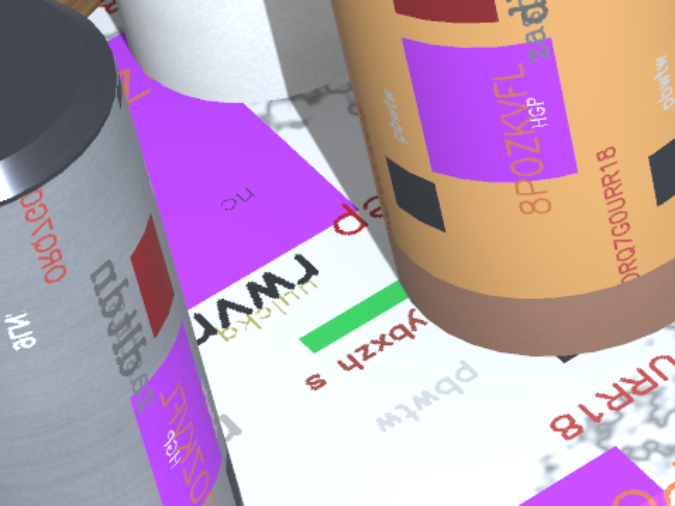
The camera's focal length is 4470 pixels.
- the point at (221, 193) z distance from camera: 867 mm
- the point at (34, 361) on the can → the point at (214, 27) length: 184 mm
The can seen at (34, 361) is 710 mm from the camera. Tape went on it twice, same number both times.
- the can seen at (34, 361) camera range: 710 mm
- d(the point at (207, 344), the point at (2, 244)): 159 mm
